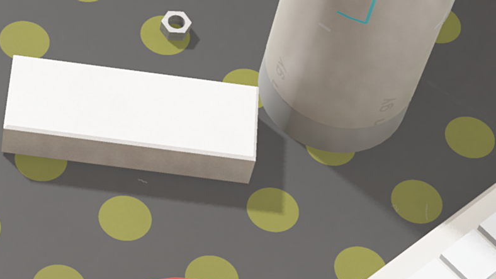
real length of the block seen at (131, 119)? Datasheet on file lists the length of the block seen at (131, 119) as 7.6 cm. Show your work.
True size = 7.6 cm (from the question)
No estimate is needed, so the answer is 7.6 cm.
